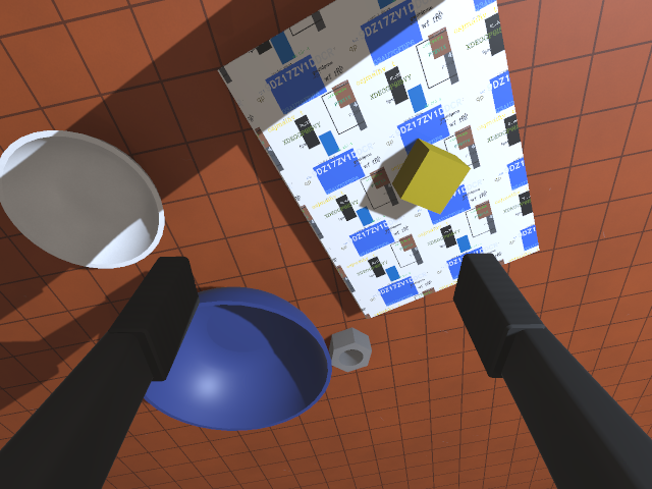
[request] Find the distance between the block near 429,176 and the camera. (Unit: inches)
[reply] 7.6 inches
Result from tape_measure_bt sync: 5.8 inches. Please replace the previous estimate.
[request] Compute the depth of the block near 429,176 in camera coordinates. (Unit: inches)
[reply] 5.8 inches
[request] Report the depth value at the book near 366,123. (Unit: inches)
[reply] 5.9 inches
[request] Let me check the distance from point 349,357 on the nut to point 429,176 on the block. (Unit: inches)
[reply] 5.5 inches
